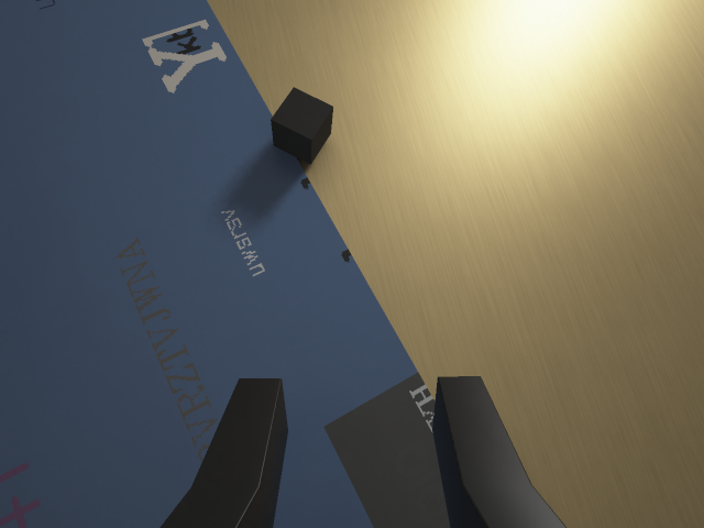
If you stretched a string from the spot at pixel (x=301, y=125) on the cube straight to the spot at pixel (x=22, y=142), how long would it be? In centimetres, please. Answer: 12
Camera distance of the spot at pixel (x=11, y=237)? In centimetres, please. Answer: 18
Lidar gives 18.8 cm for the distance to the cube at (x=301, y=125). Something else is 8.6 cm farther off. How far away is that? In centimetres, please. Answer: 27.4
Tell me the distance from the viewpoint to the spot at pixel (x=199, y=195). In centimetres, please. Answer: 19.4
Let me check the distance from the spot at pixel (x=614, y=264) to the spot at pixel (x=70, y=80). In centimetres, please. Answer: 26.2
